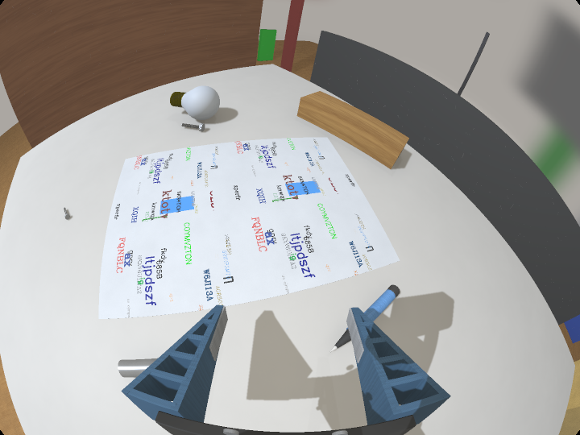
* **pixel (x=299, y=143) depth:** 30.2 centimeters.
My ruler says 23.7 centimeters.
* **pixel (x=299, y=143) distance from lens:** 23.7 centimeters.
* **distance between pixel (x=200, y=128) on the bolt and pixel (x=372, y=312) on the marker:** 24.1 centimeters.
